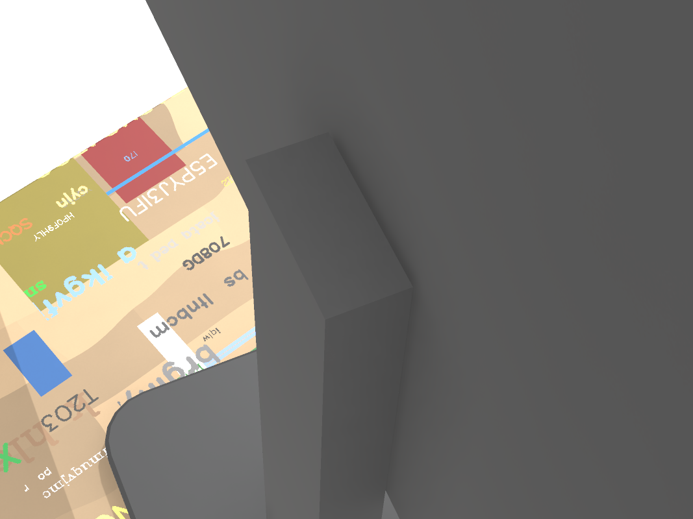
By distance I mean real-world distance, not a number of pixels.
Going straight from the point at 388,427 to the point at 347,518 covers 6.6cm.
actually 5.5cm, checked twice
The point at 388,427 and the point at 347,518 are 5.5cm apart.
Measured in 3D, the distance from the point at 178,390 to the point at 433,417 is 22.6cm.
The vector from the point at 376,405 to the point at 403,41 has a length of 11.7cm.
